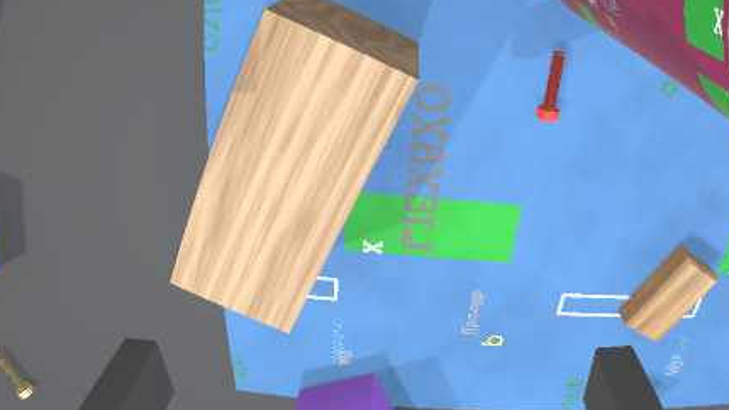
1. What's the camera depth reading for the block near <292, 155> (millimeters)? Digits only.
166
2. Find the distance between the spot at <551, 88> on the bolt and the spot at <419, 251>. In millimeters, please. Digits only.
89
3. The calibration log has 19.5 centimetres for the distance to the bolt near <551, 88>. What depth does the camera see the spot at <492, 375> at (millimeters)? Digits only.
274
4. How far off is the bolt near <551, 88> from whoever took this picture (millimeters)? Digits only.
195
